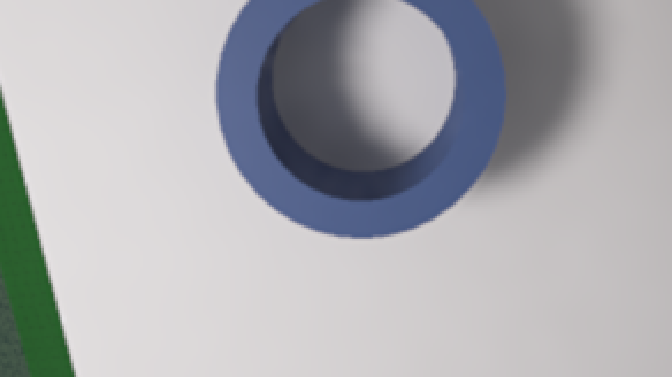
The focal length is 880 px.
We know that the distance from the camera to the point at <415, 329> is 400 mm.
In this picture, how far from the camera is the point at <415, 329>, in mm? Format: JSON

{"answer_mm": 400}

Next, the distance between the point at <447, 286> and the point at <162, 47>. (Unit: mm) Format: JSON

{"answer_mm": 160}

